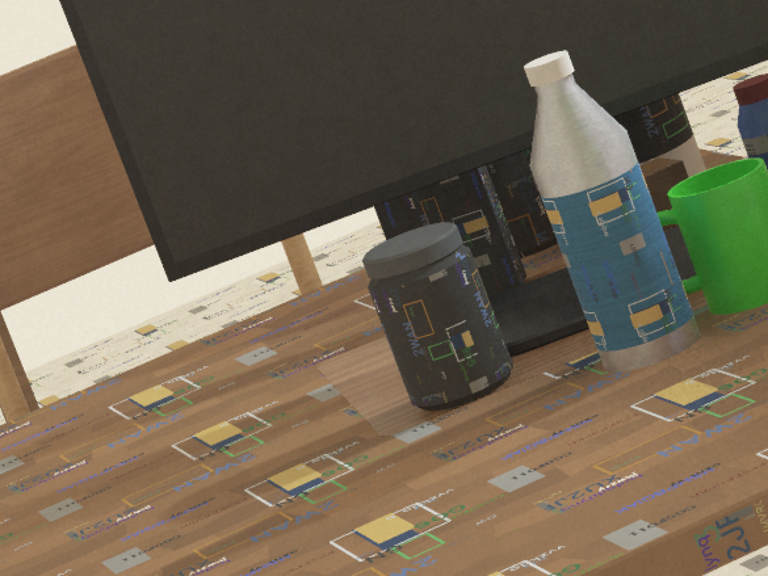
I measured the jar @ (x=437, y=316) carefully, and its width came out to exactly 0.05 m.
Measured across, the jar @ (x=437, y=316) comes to 0.05 m.
